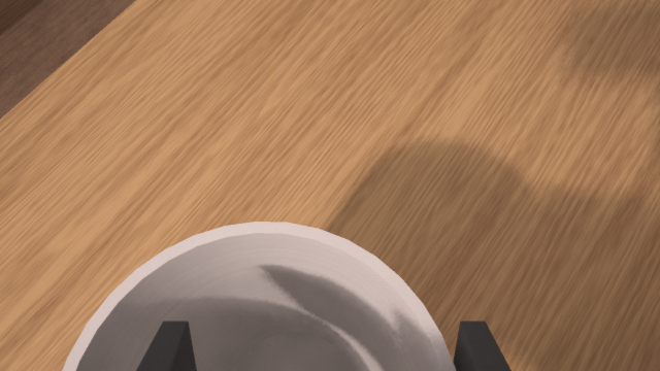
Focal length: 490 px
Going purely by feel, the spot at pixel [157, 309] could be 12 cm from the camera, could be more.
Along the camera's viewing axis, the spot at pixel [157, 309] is 12.9 cm out.
